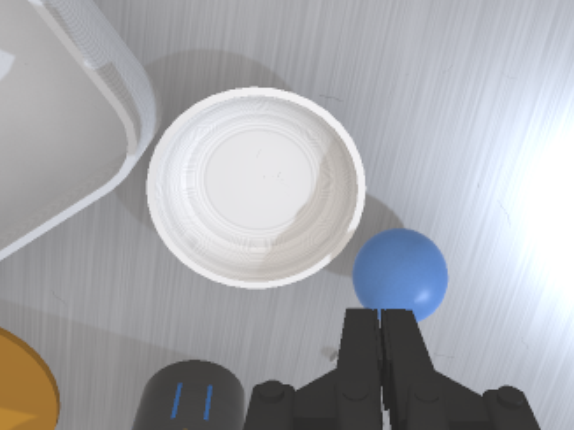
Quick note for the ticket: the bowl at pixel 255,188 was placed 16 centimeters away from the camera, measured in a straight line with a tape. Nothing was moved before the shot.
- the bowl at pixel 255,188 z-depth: 16 centimeters
